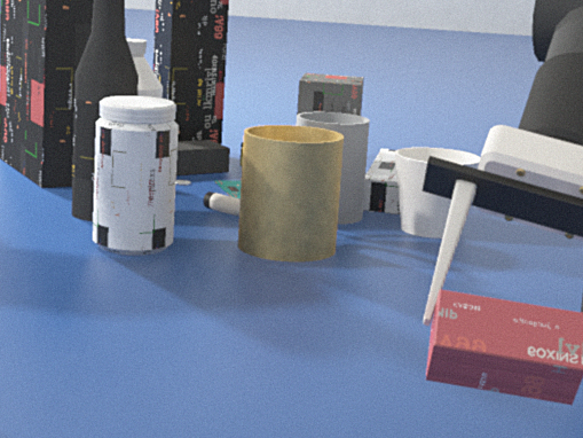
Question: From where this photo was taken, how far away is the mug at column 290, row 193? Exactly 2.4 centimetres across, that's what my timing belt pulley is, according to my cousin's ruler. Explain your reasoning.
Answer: Physical size ~ 8.7 cm
Opposite edges: (240, 190), (339, 196)
Size in pixels = sqrt((339 - 240)**2 + (196 - 190)**2) = 99 px
Focal length ~ 1180 px
Depth = focal length * physical size / size in pixels = 1180 * 8.7 / 99 = 103.7 cm
